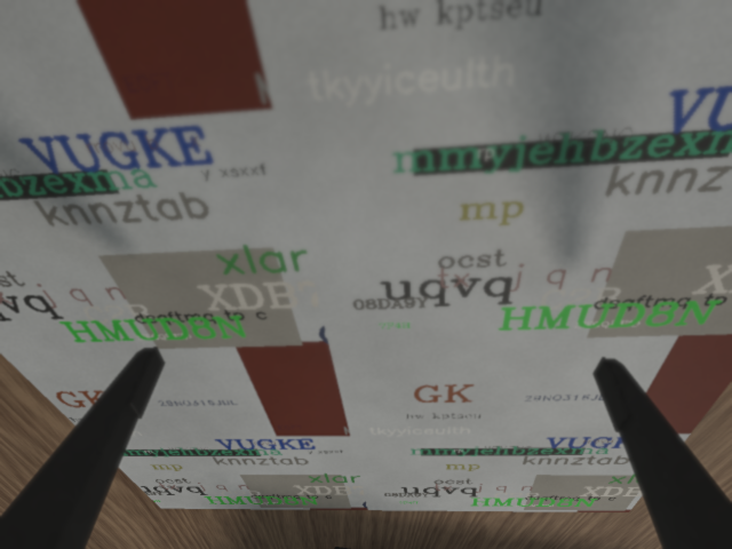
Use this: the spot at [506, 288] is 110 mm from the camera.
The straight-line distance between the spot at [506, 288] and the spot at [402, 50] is 60 mm.
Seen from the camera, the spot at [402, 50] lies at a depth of 74 mm.
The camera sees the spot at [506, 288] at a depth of 110 mm.
